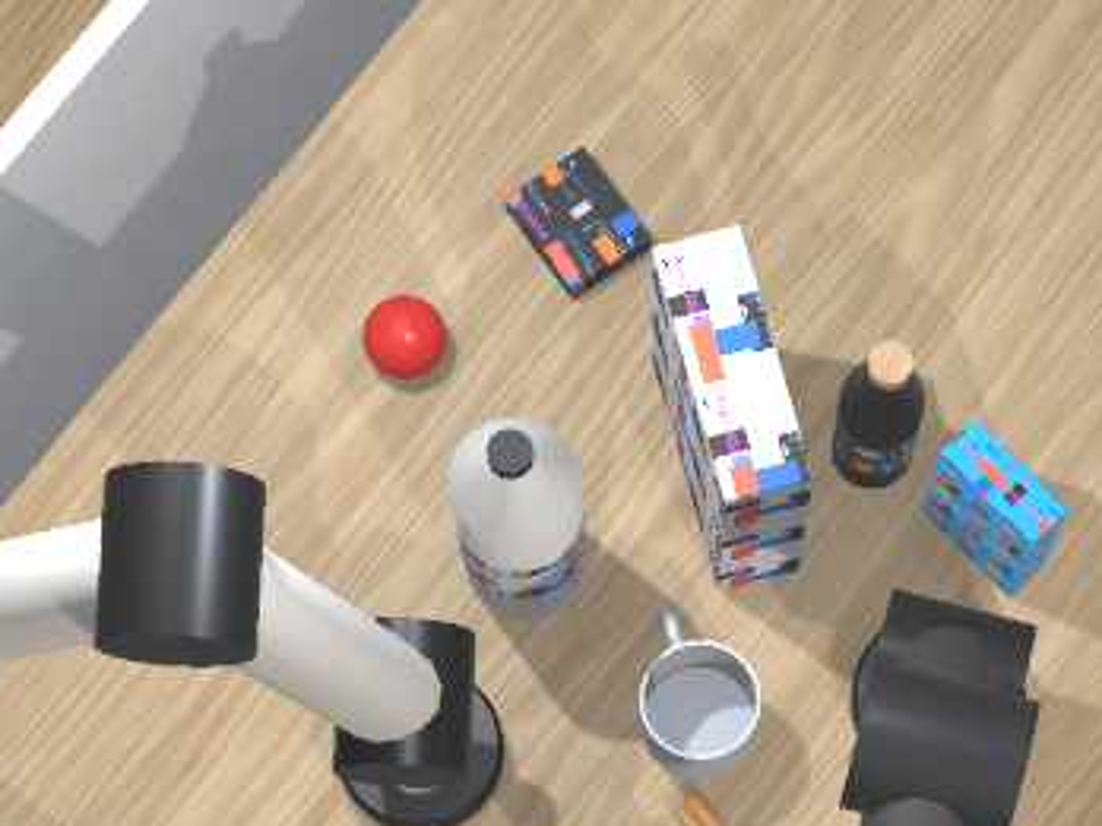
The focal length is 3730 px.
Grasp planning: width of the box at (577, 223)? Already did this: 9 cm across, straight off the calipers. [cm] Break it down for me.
Real size ≈ 9.0 cm (as stated)
Answer: 9.0 cm
